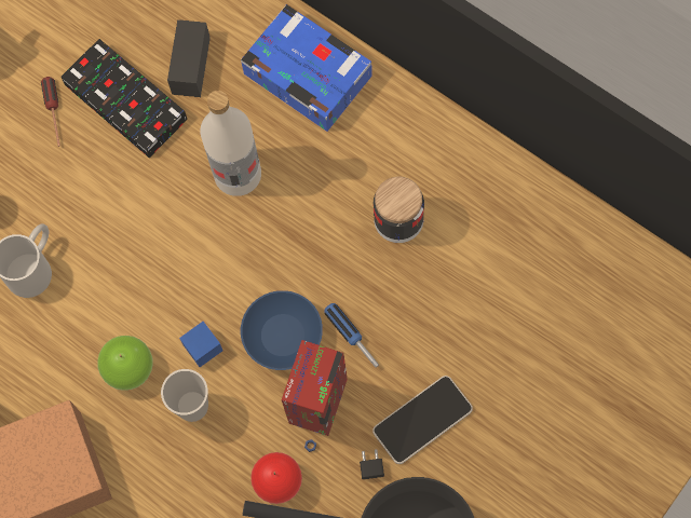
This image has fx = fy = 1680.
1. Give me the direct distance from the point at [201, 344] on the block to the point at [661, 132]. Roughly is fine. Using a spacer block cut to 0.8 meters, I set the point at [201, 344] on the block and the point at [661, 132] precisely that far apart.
0.8 meters
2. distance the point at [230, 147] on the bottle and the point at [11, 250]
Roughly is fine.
0.4 meters
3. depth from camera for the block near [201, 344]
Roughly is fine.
2.7 meters
